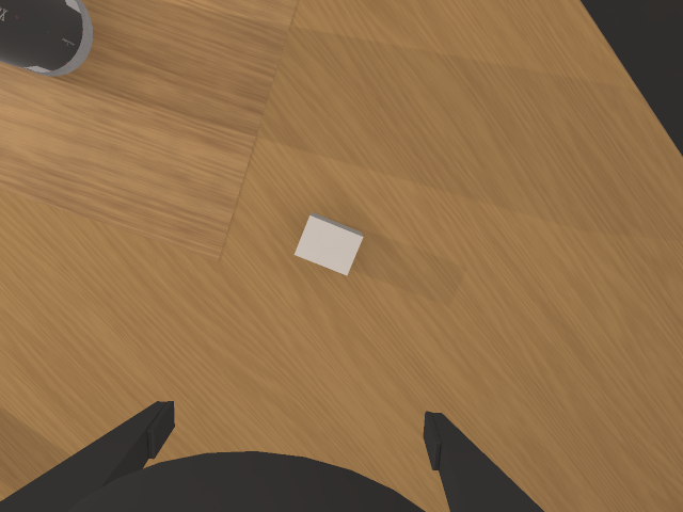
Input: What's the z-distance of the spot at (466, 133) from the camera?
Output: 38.5 cm
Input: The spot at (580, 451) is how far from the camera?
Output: 43.5 cm
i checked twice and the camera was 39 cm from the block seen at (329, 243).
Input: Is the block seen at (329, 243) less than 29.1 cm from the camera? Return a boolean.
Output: False
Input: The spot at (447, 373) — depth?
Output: 44.5 cm
